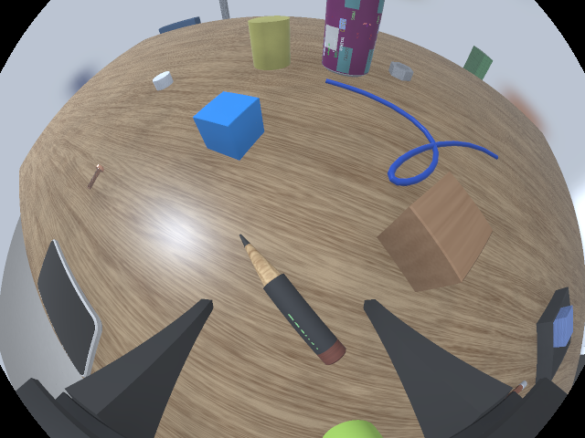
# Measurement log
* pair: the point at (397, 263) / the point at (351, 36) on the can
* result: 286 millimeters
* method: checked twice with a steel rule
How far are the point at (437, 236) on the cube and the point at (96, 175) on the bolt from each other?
364 millimeters

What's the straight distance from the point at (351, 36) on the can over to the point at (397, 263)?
286 millimeters

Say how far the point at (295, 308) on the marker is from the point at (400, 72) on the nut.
384 millimeters

